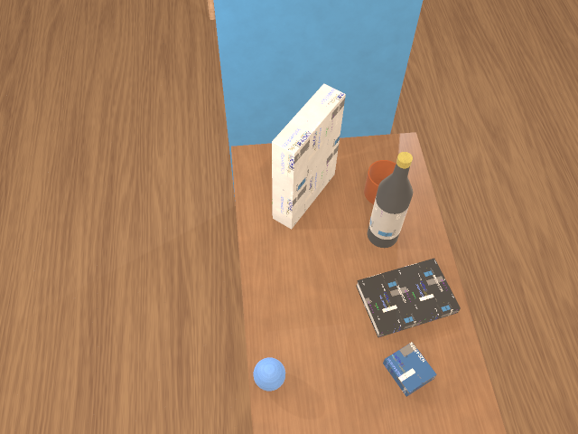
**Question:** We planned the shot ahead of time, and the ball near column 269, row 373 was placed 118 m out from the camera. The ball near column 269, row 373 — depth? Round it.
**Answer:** That 118 m doesn't fit this picture. I'd estimate 118 cm.

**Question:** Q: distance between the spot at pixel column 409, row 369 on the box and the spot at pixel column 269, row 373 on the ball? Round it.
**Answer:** Approximately 29 cm.

